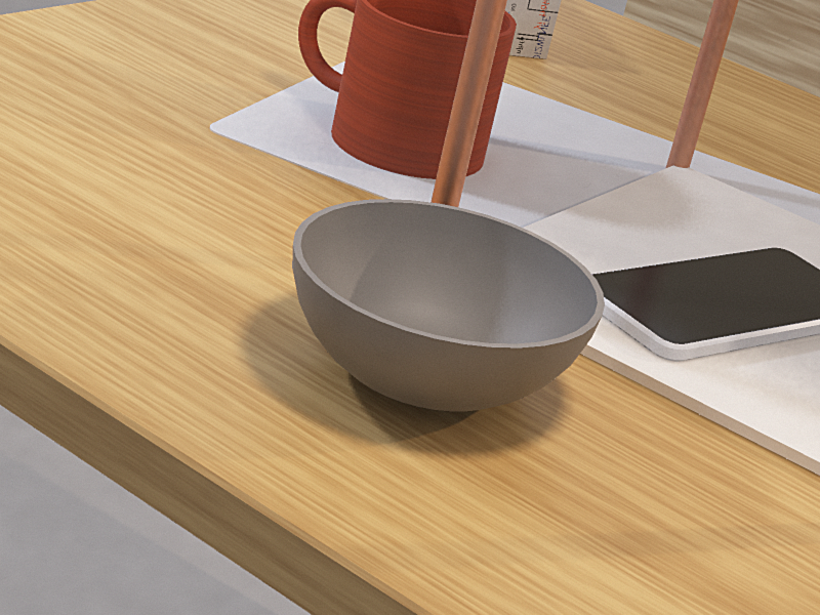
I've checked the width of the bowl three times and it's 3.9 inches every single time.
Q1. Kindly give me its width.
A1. The stated value is 3.9 inches.

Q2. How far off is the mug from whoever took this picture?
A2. The camera is 30.3 inches from the mug.

